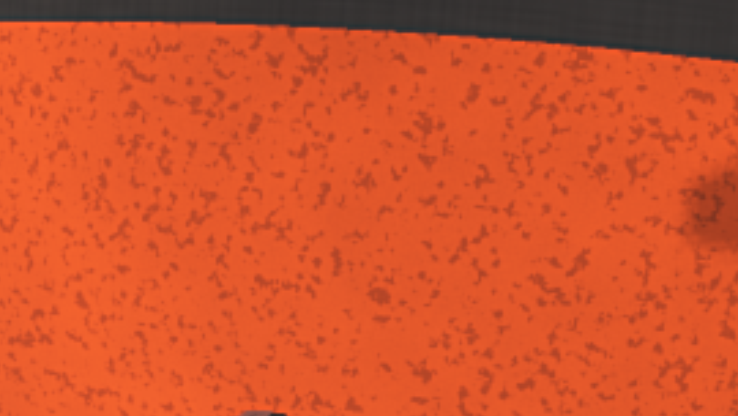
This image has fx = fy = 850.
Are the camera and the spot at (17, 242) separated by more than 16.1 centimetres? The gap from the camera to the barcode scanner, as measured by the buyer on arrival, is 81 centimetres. Yes
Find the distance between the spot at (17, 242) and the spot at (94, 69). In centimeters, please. 5.5
